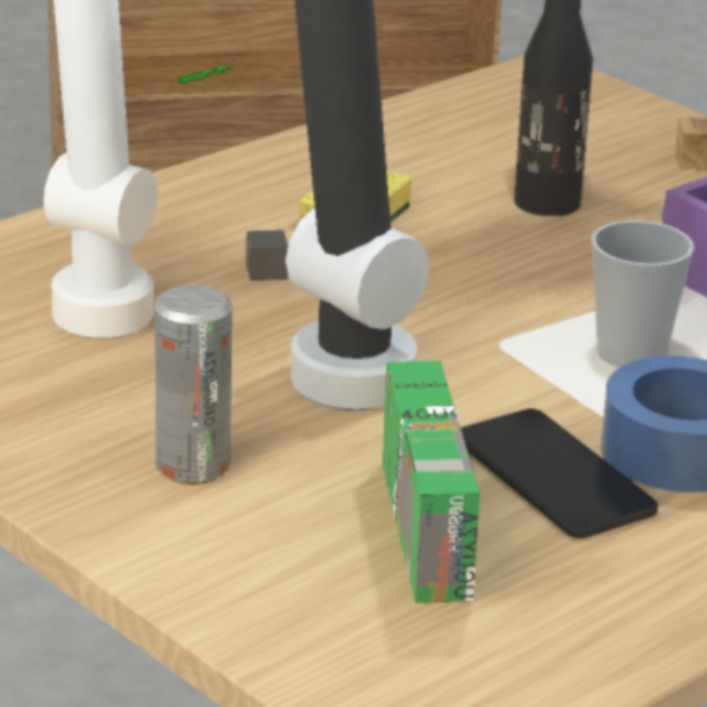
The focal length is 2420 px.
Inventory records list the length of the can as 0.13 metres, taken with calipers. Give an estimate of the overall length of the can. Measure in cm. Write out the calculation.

True size = 13.0 cm (from the question)
So the length is 13.0 cm.
